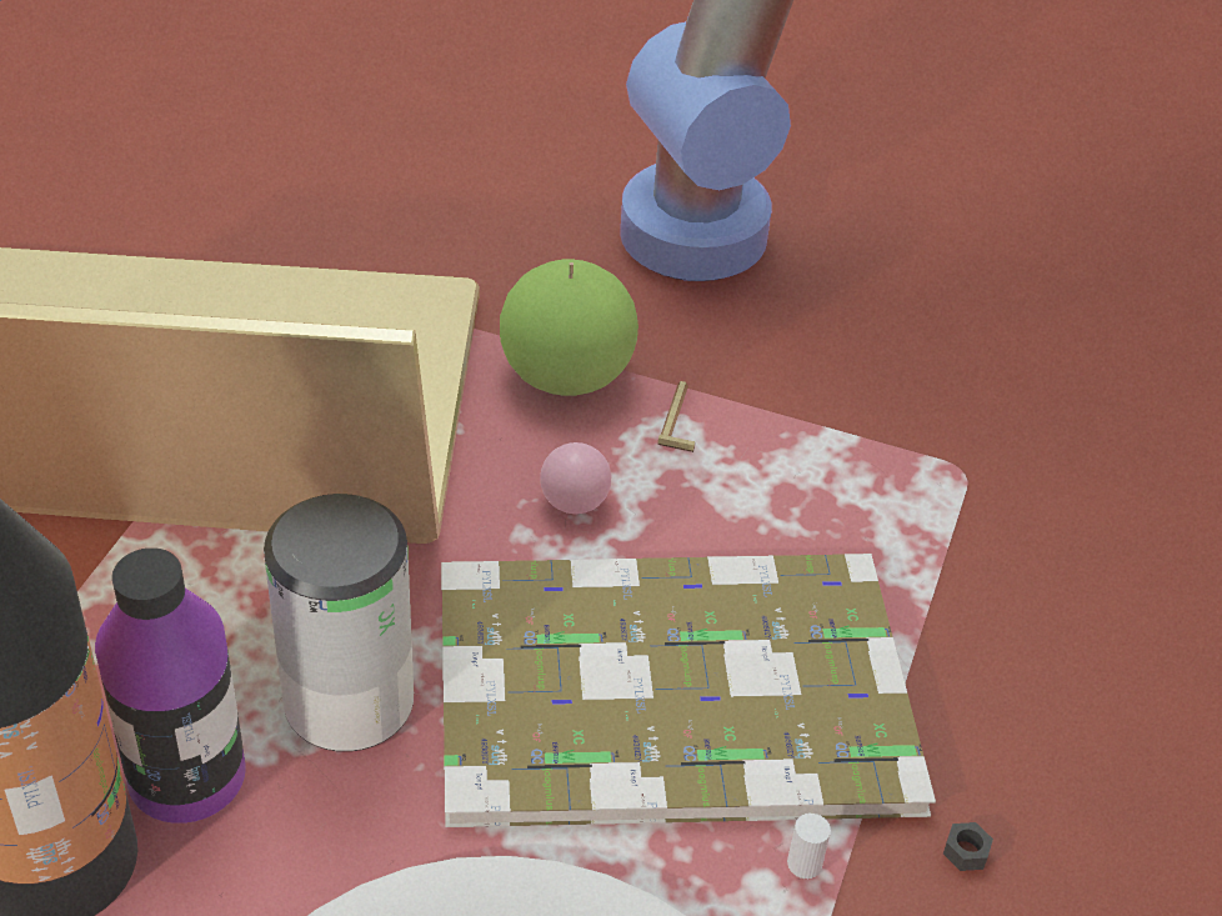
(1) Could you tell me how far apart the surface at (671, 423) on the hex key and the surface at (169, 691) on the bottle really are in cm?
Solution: 38 cm.
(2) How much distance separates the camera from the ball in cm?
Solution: 94.1 cm.
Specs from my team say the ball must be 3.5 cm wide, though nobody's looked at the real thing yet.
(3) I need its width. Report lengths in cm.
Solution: 3.8 cm.
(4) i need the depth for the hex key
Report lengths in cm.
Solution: 101.4 cm.
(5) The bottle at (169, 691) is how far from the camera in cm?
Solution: 75.3 cm.
